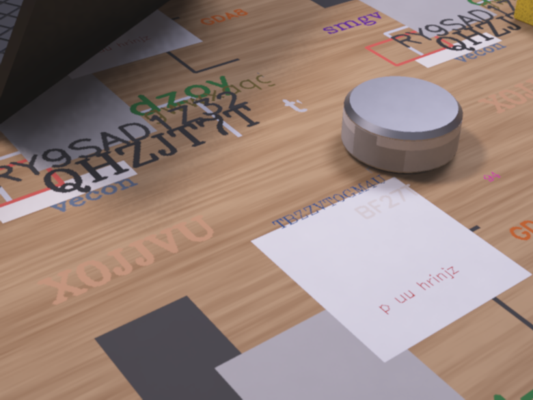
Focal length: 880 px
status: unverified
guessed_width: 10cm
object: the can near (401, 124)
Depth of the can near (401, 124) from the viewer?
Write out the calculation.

True span ~ 8.2 cm
Edges: (342, 116), (459, 133)
Span in the image = sqrt((459 - 342)**2 + (133 - 116)**2) = 118 px
Depth = focal length * true span / span in the image = 880 * 8.2 / 118 = 61.2 cm
